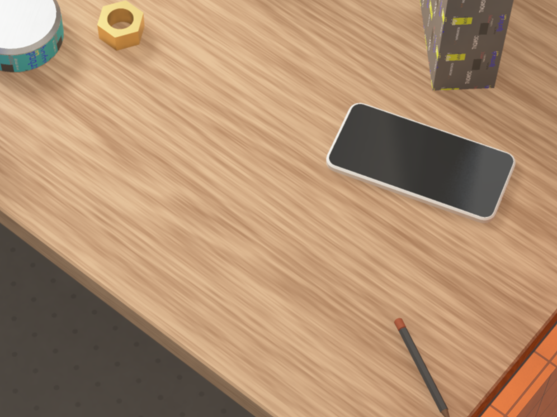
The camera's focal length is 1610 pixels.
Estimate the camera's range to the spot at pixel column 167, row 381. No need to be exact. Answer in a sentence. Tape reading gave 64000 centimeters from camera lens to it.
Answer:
Roughly 203 centimeters. The 64000 centimeters figure must have the wrong number or unit.
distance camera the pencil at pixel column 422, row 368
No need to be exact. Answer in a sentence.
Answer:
The depth is 132 centimeters.
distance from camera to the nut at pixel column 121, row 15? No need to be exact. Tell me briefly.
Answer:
Looks like 150 centimeters.
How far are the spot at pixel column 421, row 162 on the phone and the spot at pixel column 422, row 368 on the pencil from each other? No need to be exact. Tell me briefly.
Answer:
Straight line: 20 centimeters.
